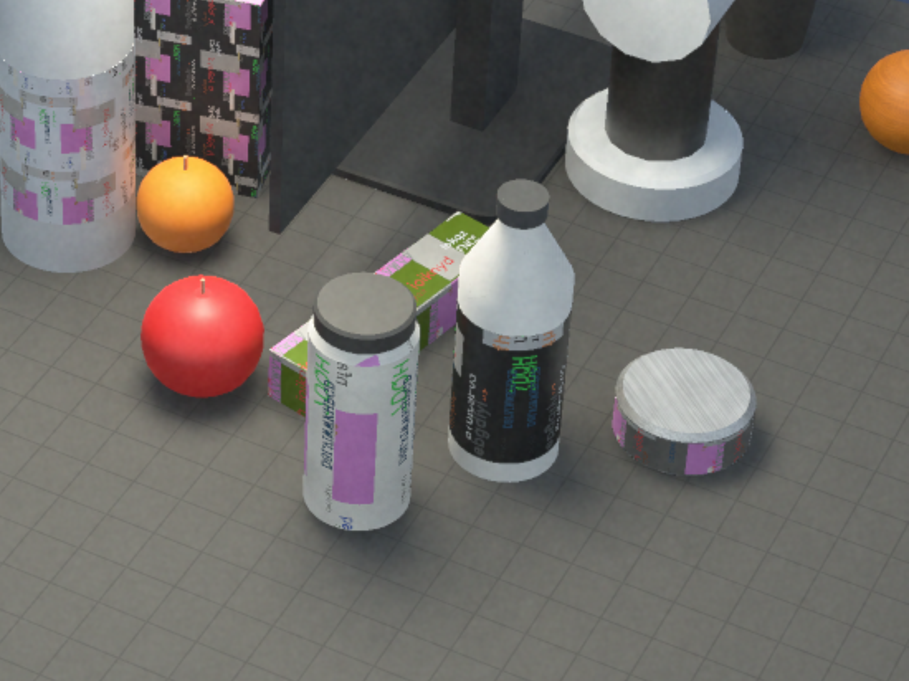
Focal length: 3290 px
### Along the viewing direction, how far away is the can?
That's 1.97 m.

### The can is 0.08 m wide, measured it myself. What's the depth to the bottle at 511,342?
The camera is 1.84 m from the bottle at 511,342.

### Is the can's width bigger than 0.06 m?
Yes

